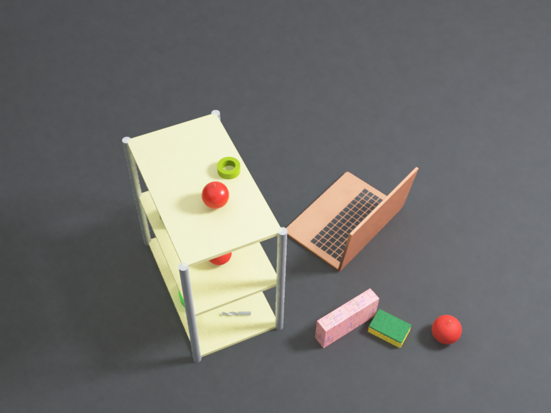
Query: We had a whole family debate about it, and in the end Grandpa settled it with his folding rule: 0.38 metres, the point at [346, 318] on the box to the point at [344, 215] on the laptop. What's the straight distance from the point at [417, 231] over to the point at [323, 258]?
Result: 0.29 metres.
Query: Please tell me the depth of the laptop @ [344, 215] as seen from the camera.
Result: 2.11 metres.
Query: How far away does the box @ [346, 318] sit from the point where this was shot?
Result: 1.82 metres.
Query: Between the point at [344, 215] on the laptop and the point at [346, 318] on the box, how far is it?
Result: 0.38 metres.
